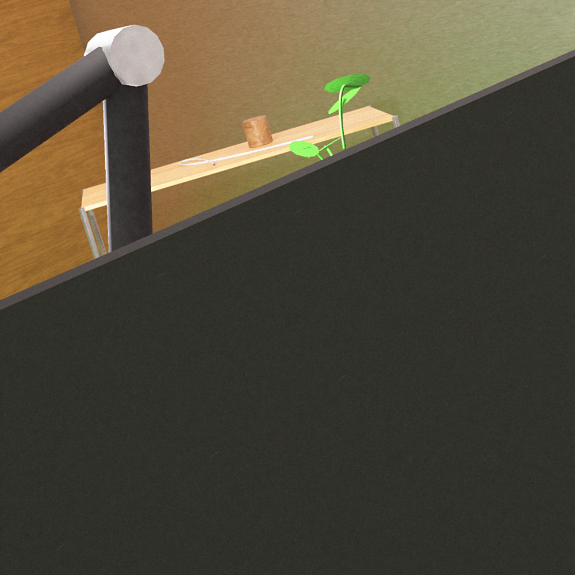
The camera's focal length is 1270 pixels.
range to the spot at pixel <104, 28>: 553.4 centimetres.
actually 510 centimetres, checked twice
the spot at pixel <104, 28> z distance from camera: 510 centimetres.
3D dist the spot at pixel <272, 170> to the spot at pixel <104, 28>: 93 centimetres.
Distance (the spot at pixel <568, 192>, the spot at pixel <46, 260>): 431.4 centimetres.
